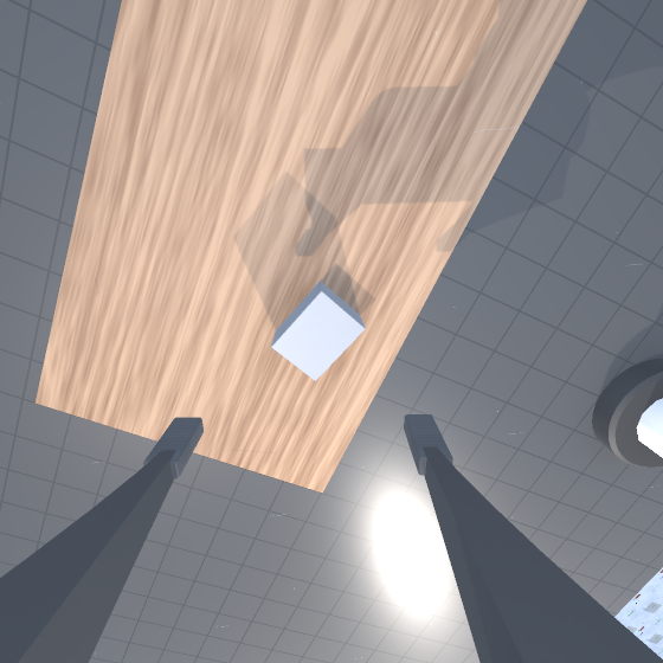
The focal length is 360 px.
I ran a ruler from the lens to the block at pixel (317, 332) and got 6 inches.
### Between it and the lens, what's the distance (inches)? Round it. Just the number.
6

